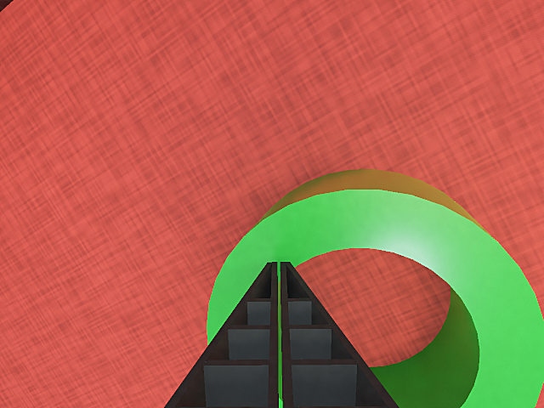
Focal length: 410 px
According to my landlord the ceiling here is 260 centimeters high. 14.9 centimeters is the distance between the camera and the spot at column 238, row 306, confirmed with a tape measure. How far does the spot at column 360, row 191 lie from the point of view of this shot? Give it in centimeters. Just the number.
18.1
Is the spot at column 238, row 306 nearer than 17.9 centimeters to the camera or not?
Yep
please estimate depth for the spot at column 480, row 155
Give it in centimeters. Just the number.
22.8
